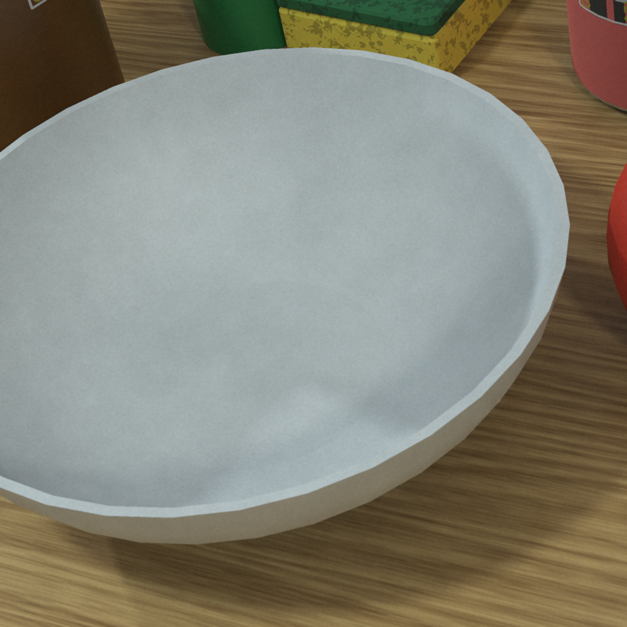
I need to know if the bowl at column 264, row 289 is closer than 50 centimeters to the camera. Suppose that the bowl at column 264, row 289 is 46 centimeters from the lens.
Yes.
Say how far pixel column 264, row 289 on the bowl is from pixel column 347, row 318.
About 2.8 centimeters.
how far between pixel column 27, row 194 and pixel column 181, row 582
About 12.4 centimeters.
